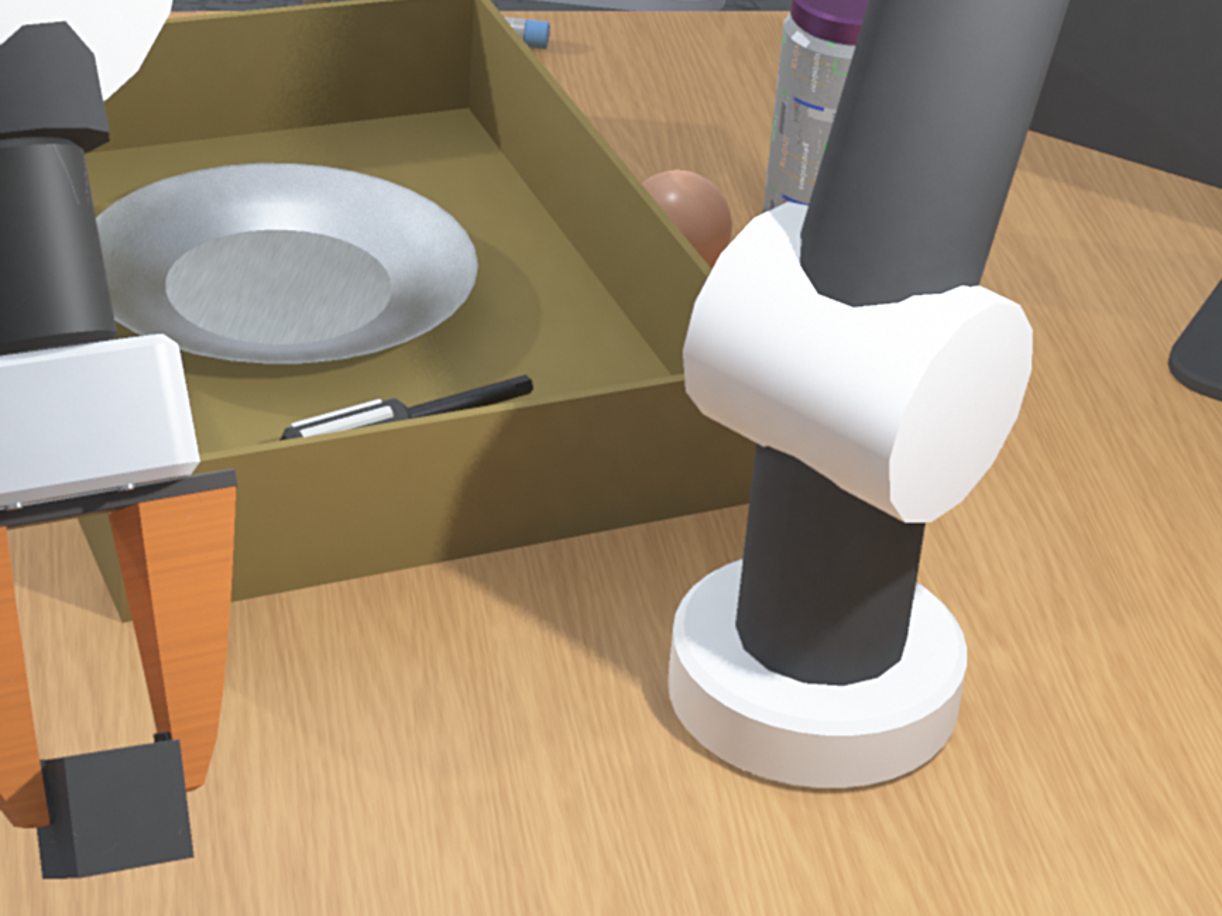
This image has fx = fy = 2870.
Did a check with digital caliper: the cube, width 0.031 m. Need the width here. 0.031 m
